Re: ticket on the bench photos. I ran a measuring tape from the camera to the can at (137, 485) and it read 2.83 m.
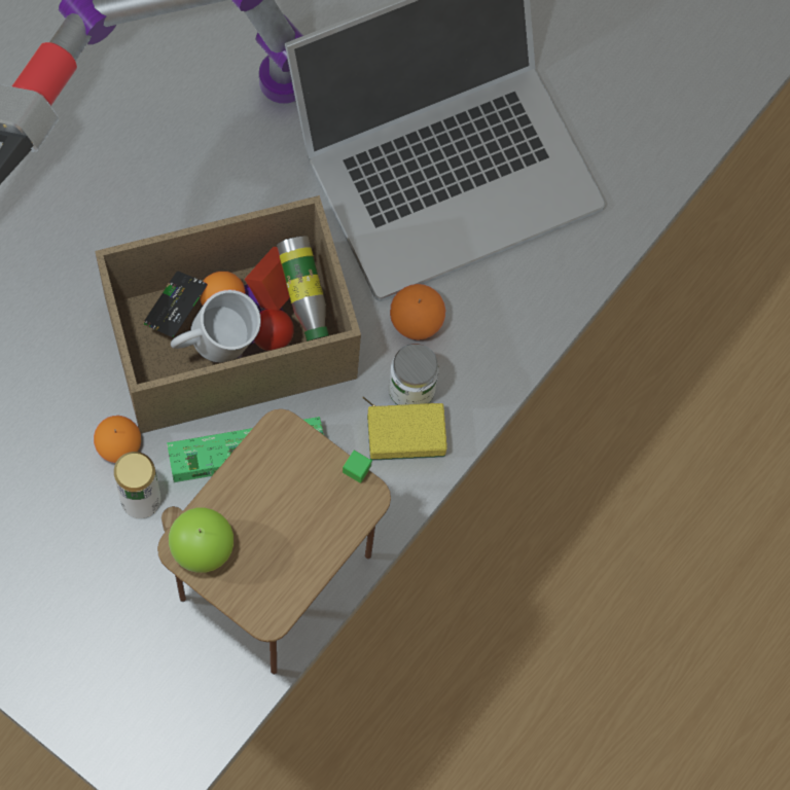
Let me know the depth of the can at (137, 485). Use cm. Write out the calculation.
Distance from the camera ≈ 283.0 cm (your figure)
No estimate is needed, so the answer is 283.0 cm.
